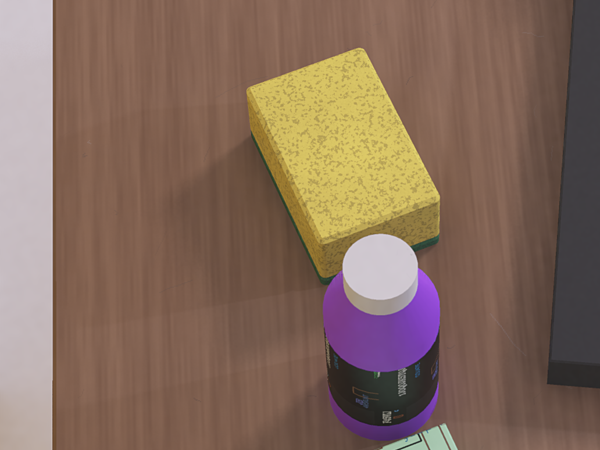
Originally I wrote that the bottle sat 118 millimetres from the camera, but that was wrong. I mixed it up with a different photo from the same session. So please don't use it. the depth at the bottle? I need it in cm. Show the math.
Actual size ≈ 4.7 cm
Edges: (324, 337), (439, 337)
Size in pixels = 439 - 324 = 115 px
Focal length ≈ 2310 px
Distance = focal length × actual size / size in pixels = 2310 × 4.7 / 115 = 94.4 cm
